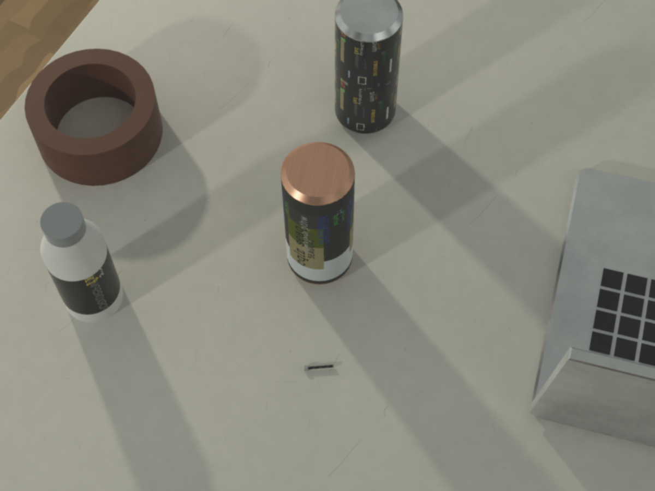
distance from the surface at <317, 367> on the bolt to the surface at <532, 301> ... 18.1 centimeters
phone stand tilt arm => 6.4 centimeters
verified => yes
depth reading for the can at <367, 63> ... 89 centimeters
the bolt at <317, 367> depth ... 87.5 centimeters
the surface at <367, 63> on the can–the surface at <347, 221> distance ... 13.6 centimeters
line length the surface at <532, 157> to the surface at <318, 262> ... 22.3 centimeters
